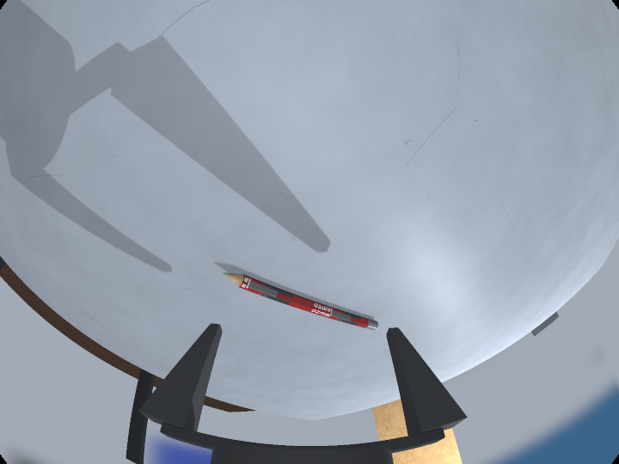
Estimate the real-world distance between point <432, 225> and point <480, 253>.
around 6.8 cm
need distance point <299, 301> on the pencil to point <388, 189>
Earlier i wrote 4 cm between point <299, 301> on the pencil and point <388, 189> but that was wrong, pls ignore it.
around 8.8 cm
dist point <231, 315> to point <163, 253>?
around 7.1 cm
